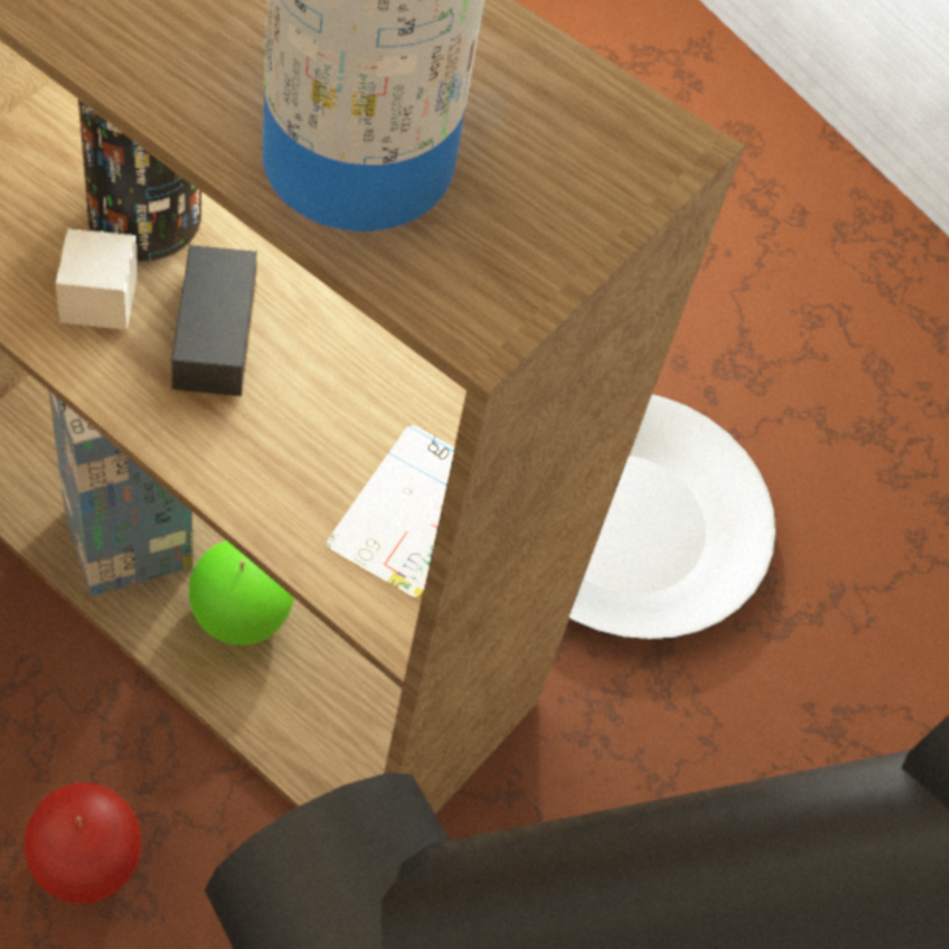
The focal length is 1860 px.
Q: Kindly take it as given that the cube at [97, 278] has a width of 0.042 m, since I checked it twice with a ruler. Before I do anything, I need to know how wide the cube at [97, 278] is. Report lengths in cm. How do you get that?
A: Physical size ~ 4.2 cm, as given
So the width is 4.2 cm.
